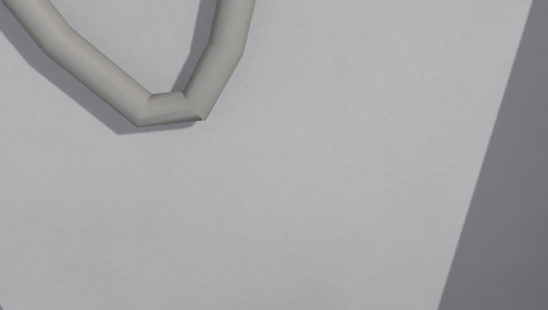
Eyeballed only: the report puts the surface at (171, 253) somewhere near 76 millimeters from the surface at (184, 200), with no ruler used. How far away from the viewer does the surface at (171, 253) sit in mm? Roughly 89 millimeters from the viewpoint.
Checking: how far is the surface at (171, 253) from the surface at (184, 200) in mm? The distance is about 9 millimeters.
